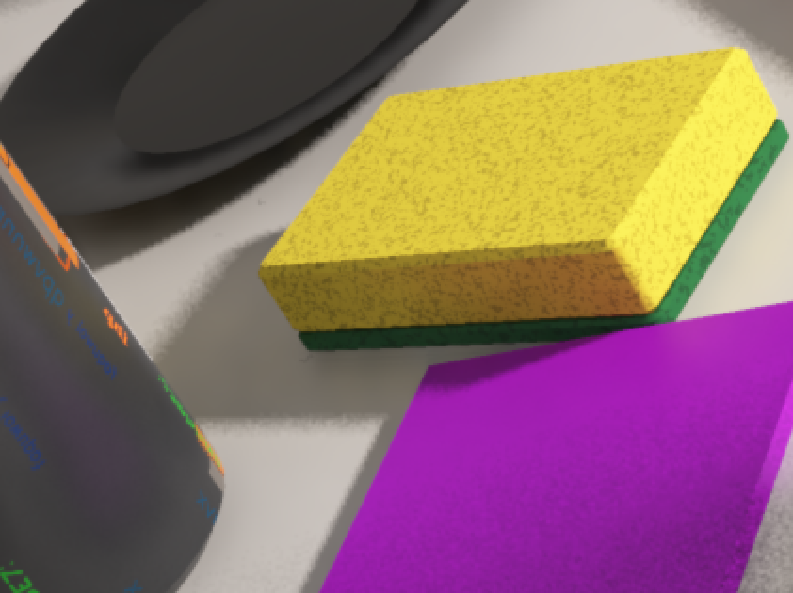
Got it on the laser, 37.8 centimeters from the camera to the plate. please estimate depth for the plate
37.8 centimeters
